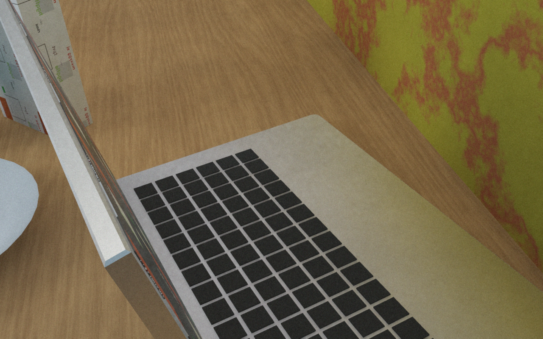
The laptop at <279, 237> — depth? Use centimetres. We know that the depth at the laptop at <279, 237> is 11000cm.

About 43cm, going by the photo. Is 11000cm a typo?

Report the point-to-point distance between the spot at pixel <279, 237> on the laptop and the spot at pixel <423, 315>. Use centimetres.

12cm

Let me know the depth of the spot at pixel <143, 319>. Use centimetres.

17cm

